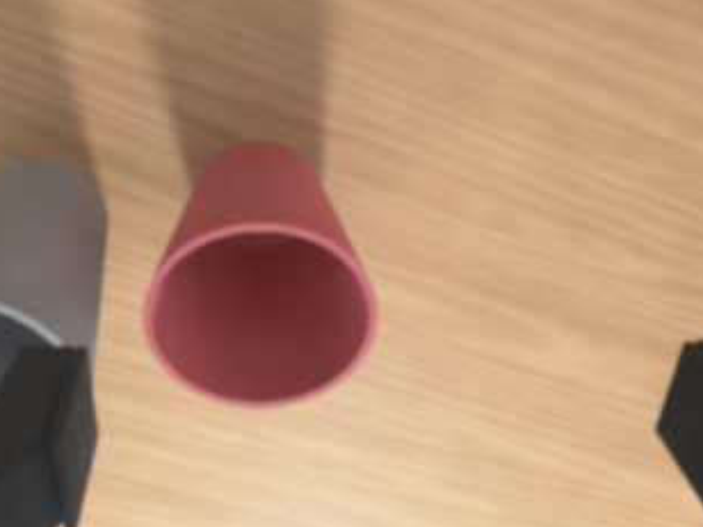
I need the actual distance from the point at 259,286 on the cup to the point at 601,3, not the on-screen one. 182 millimeters
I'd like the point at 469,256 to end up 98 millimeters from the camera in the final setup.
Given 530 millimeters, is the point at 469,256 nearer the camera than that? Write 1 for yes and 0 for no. 1
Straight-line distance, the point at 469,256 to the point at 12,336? 210 millimeters
